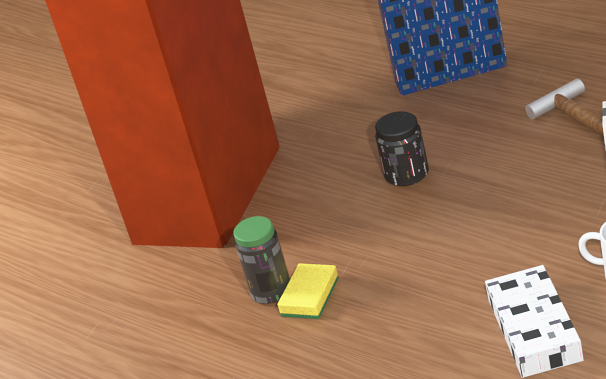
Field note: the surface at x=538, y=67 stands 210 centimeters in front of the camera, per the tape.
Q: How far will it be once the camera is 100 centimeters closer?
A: 110 centimeters
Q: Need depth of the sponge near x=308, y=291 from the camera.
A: 178 centimeters
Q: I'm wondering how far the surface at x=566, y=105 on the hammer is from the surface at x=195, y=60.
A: 50 centimeters
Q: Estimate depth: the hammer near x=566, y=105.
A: 198 centimeters
